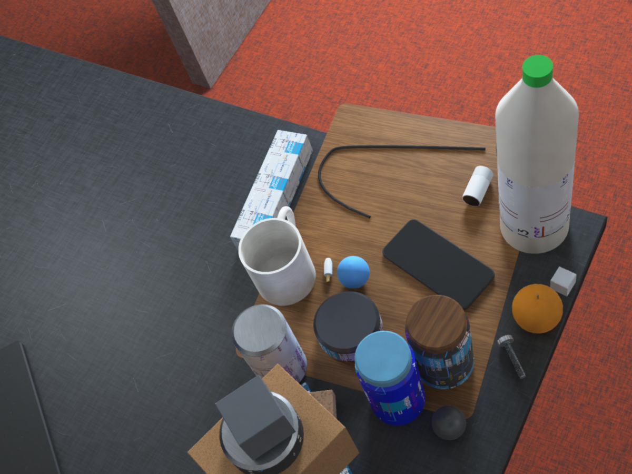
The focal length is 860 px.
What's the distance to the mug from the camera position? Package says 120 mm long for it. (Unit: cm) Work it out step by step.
Physical size = 12.0 cm (given)
Edges: (259, 221), (299, 301)
Size in the image = sqrt((299 - 259)^2 + (301 - 221)^2) = 89 px
Depth = focal length * physical size / size in the image = 860 * 12.0 / 89 = 116.0 cm
